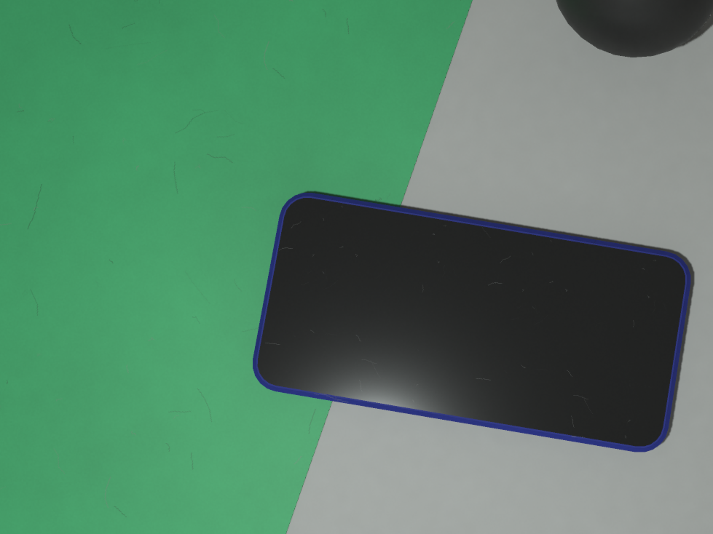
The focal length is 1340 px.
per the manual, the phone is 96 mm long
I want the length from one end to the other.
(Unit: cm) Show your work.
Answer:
Physical size ≈ 9.6 cm (as stated)
No estimate is needed, so the answer is 9.6 cm.
